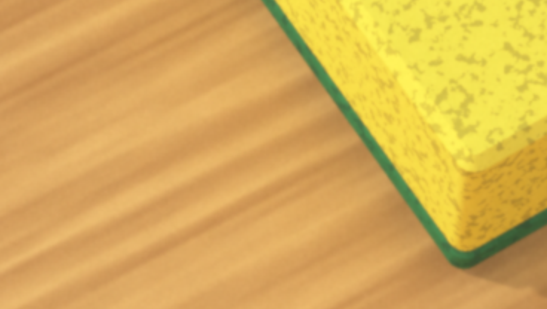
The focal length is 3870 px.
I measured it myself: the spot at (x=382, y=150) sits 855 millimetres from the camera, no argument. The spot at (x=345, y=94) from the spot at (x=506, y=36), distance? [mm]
52 millimetres

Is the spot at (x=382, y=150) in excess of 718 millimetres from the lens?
Yes

